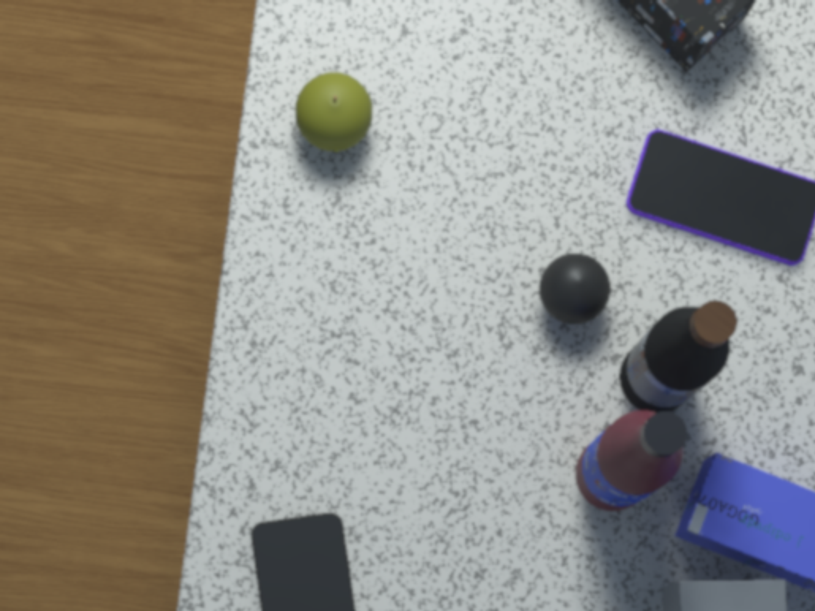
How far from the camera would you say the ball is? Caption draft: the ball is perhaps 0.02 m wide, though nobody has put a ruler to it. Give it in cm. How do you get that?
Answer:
Physical size ≈ 5.4 cm
Endpoints: (540, 288), (610, 288)
Size in the image = 610 - 540 = 70 px
Focal length ≈ 2110 px
Depth = focal length · physical size / size in the image = 2110 · 5.4 / 70 = 162.8 cm
